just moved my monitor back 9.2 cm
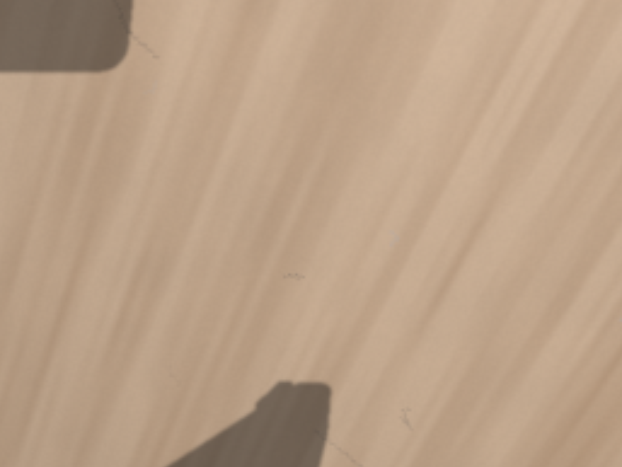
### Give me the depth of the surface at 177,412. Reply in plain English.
Maybe 19.1 cm.

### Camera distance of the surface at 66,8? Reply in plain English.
Somewhere near 15.4 cm.

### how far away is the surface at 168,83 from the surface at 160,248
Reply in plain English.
Looks like 3.2 cm.

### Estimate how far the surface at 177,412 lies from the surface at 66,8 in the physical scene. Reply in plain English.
They're about 8.5 cm apart.

